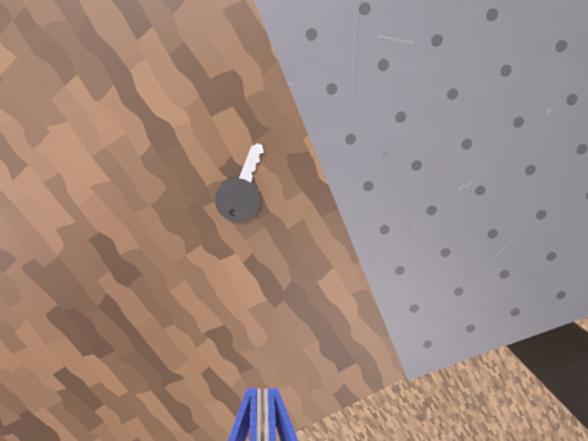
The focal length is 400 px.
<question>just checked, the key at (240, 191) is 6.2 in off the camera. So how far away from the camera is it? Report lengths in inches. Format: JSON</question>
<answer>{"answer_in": 6.2}</answer>
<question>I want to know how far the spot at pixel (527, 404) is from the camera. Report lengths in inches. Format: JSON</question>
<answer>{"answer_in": 39.1}</answer>
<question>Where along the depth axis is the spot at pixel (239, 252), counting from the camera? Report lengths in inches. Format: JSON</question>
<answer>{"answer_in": 6.6}</answer>
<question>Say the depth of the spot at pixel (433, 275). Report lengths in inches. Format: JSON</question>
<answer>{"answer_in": 7}</answer>
